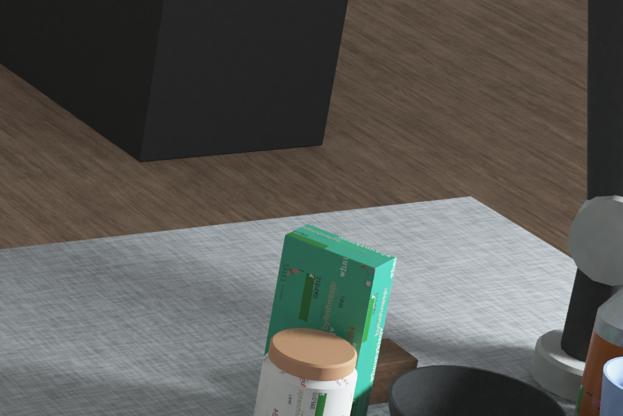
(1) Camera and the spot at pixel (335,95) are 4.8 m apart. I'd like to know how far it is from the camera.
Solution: It's 4.8 m away.
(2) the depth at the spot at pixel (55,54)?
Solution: It's 4.48 m away.
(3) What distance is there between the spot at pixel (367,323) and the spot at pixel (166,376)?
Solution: It comes to 0.2 m.
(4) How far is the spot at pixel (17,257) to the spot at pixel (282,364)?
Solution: 0.4 m
